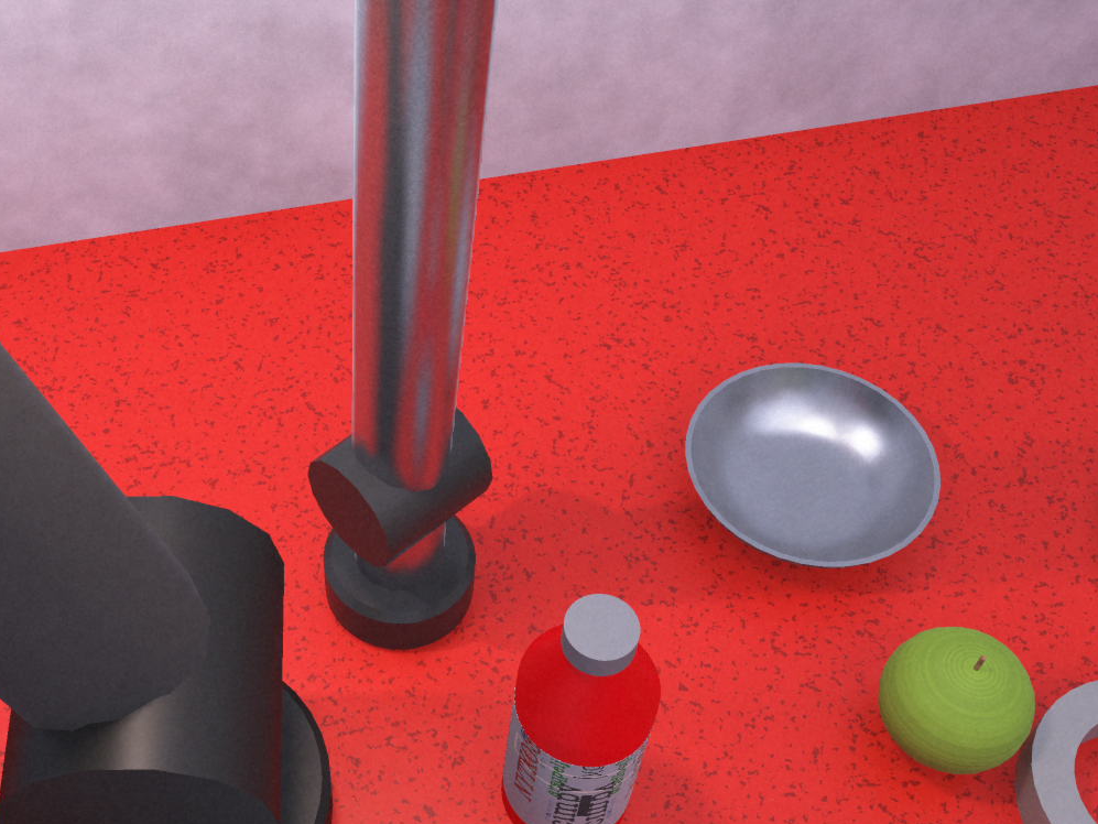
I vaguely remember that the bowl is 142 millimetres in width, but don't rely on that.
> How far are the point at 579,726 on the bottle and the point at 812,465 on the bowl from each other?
290 millimetres.
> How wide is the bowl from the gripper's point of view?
132 millimetres.
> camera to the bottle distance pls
603 millimetres.
